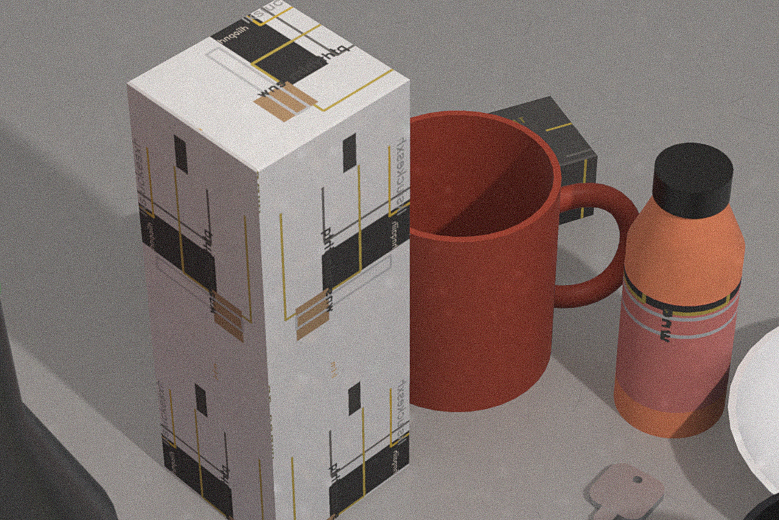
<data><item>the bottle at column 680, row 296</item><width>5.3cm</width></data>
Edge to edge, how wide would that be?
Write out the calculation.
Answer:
Real span ≈ 5.3 cm (given)
Answer: 5.3 cm
